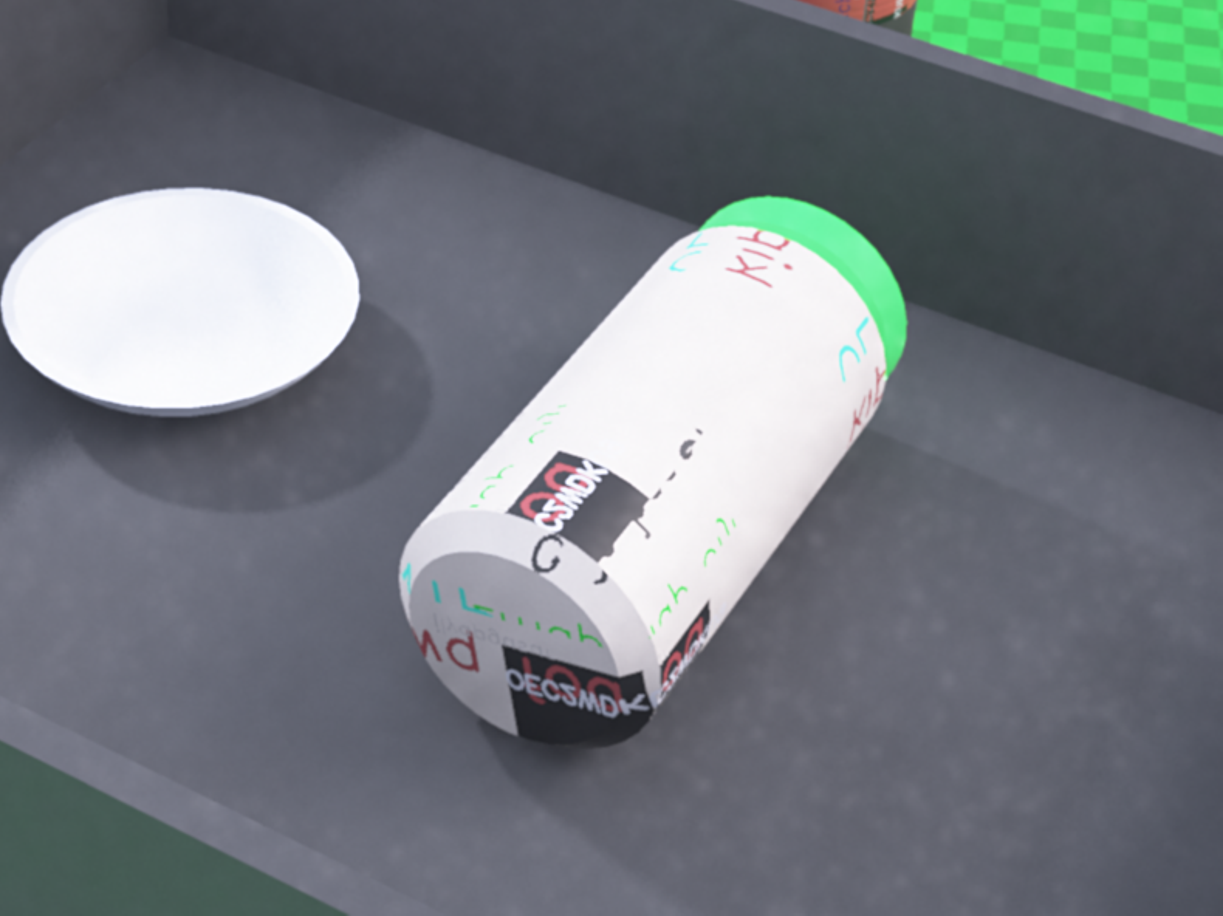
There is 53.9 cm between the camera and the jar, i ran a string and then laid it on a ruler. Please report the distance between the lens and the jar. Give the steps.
Distance from the camera = 53.9 cm (from the question)
No estimate is needed, so the answer is 53.9 cm.
